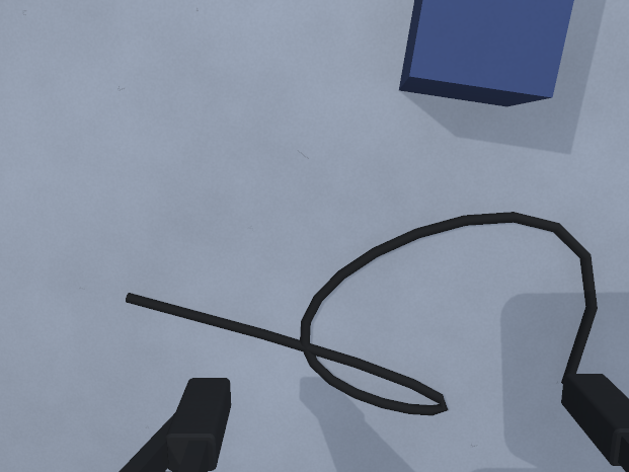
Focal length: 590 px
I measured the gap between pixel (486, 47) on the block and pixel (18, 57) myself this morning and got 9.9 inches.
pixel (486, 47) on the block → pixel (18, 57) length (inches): 9.9
